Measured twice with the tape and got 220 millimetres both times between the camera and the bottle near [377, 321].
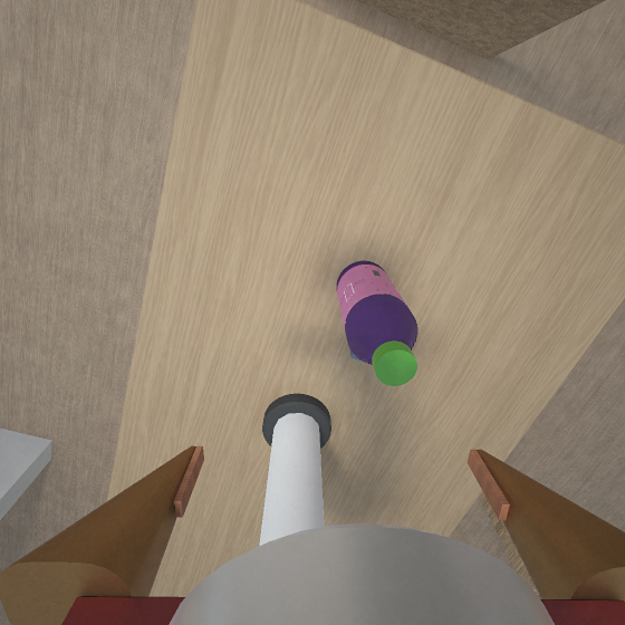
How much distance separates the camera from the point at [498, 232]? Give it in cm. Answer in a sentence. The camera is separated from the point at [498, 232] by 30.6 centimetres.
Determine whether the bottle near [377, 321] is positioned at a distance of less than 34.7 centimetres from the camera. Yes.
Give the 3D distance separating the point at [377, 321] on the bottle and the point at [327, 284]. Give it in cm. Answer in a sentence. A straight line from the point at [377, 321] on the bottle to the point at [327, 284] would be 11 centimetres long.
